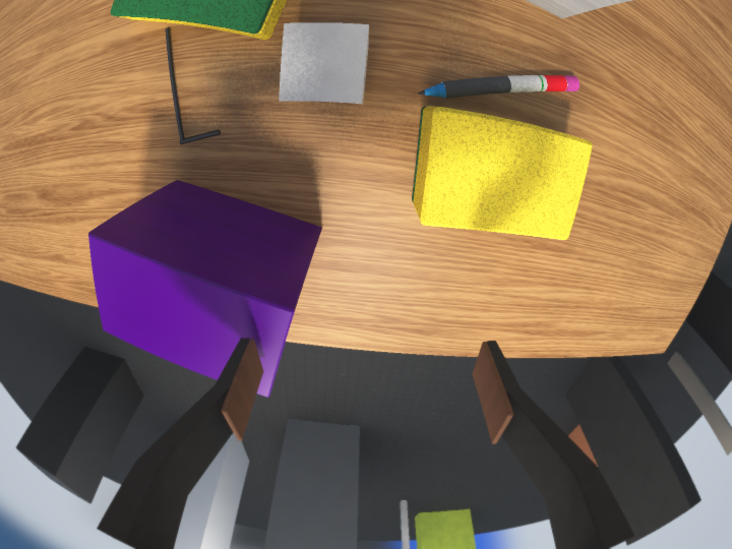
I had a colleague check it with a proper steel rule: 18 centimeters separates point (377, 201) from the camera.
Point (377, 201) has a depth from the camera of 18 centimeters.
